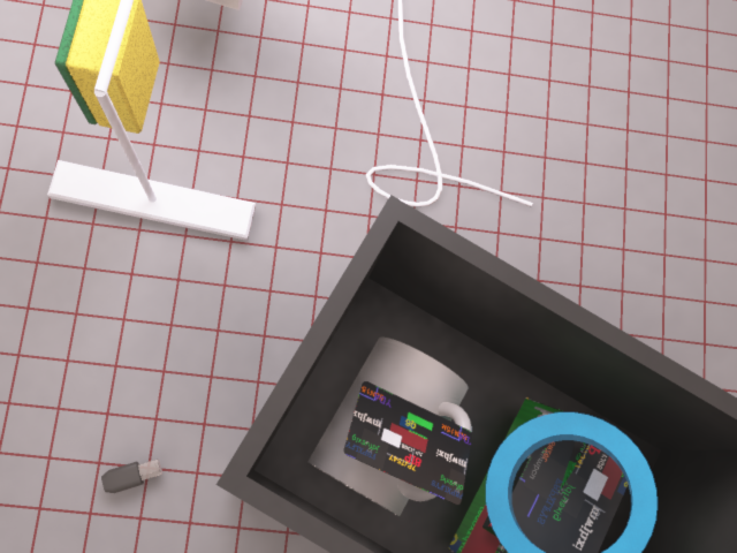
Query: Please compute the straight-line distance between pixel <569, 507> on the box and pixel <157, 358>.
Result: 0.325 metres
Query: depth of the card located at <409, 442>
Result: 0.521 metres
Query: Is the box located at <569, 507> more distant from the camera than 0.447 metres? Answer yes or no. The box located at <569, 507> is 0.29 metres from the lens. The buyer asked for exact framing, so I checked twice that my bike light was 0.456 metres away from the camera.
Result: no
